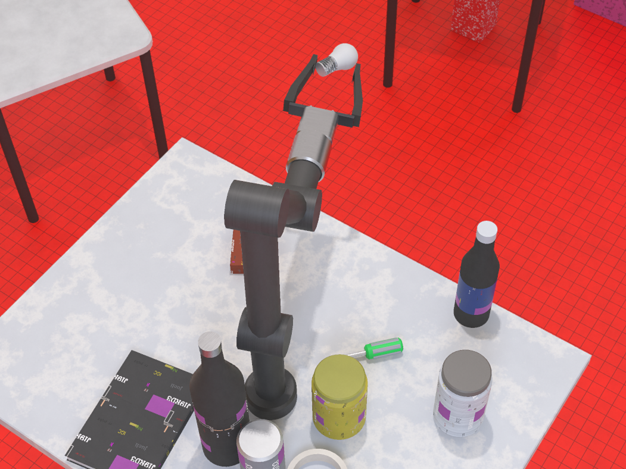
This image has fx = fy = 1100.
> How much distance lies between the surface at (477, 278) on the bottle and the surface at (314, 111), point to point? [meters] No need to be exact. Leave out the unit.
0.4
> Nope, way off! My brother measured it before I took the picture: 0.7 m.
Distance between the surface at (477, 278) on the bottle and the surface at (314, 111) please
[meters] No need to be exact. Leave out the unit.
0.7
